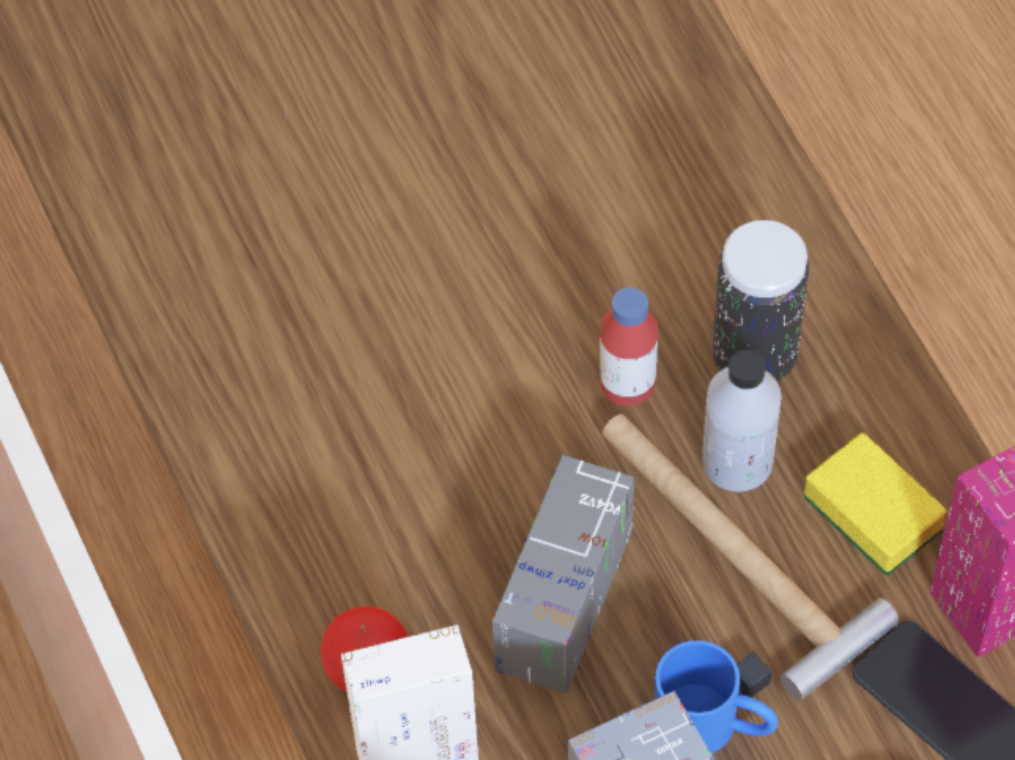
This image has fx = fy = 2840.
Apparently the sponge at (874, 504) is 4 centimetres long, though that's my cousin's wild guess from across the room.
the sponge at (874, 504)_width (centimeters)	7
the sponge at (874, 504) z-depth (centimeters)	240
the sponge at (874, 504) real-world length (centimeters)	11
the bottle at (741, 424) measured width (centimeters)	6
